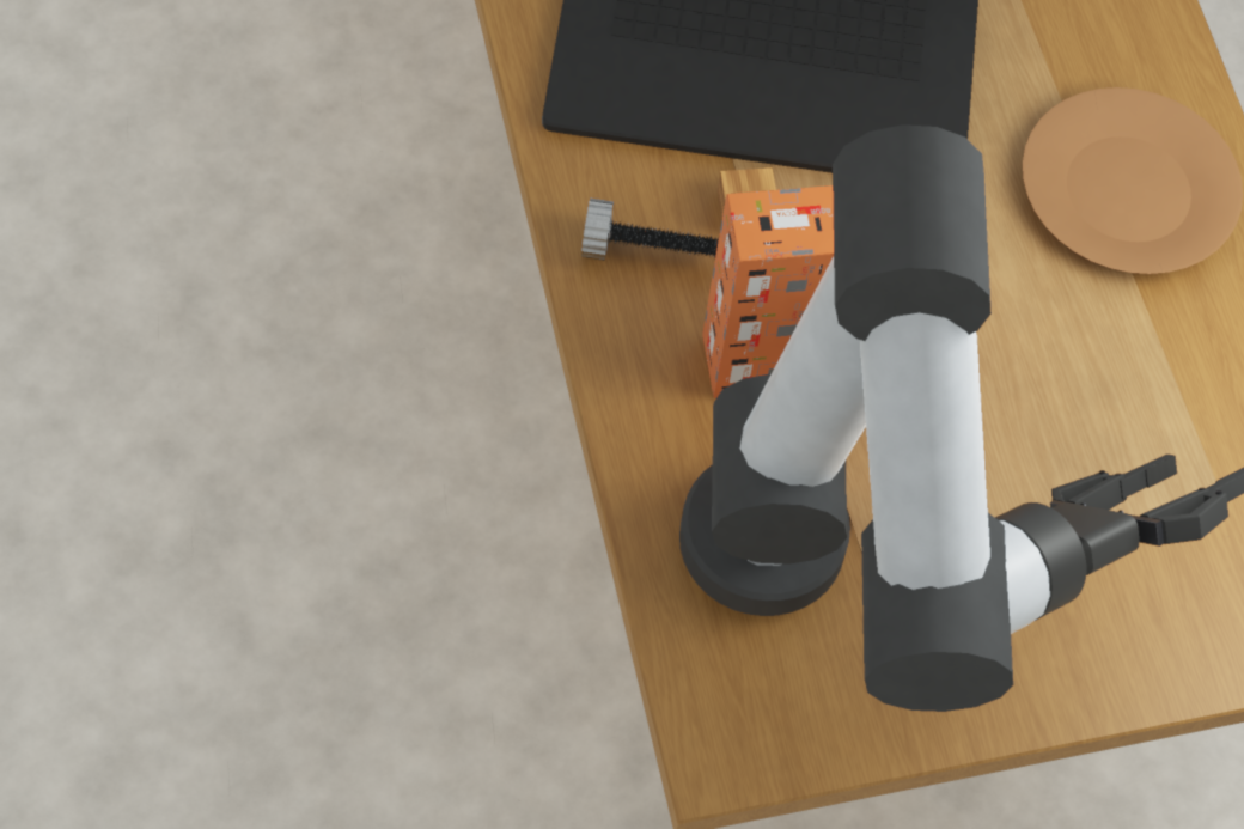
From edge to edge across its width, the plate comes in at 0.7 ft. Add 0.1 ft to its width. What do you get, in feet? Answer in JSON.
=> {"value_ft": 0.8}
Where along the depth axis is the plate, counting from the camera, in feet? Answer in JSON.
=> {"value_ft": 8.5}
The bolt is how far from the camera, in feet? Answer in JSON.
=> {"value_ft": 8.1}
